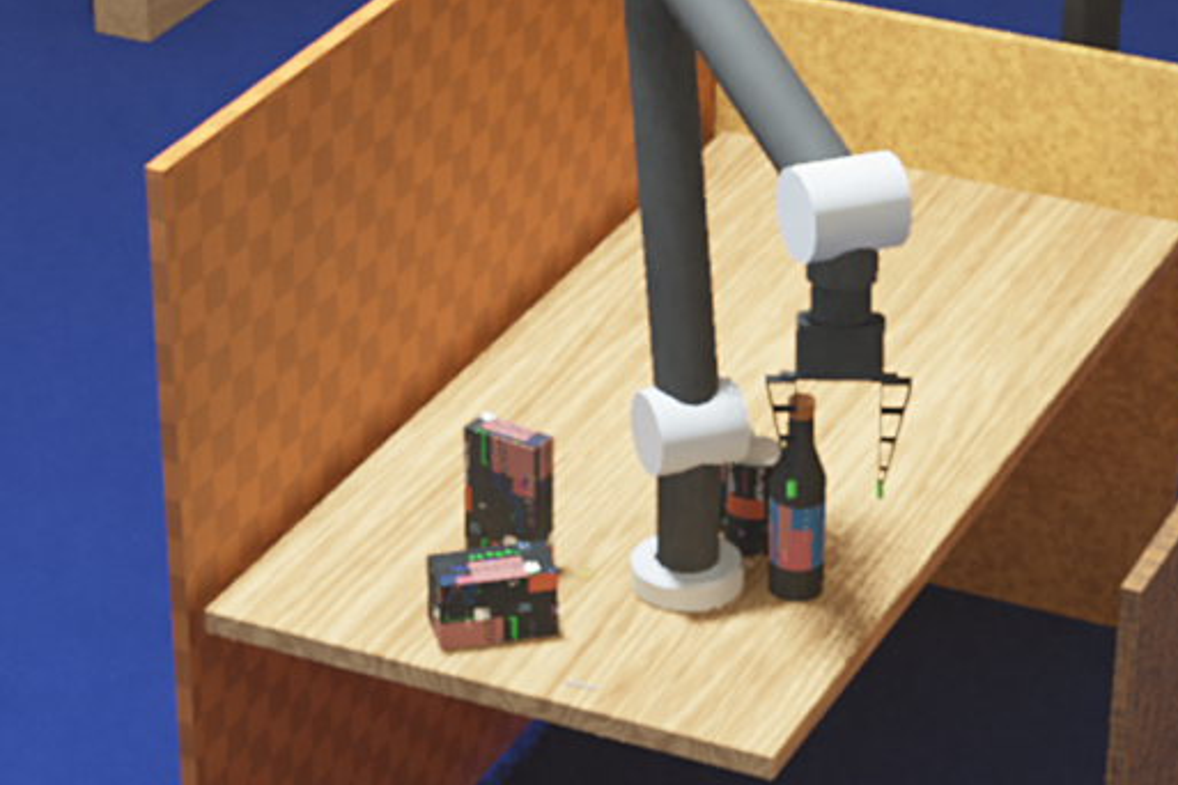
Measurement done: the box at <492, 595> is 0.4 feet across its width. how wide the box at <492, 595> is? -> 0.4 feet wide.
